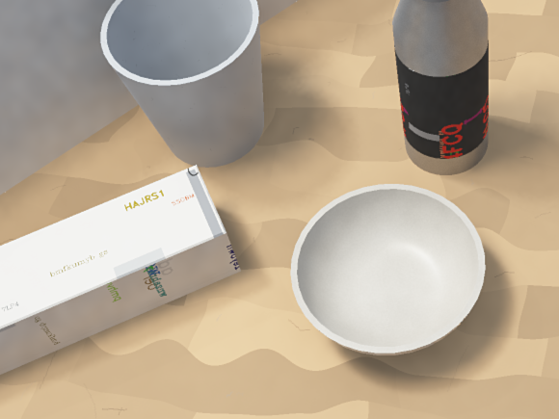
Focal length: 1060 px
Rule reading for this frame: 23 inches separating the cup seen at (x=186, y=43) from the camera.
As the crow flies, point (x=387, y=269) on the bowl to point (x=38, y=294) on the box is 7 inches.
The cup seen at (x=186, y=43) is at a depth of 23 inches.
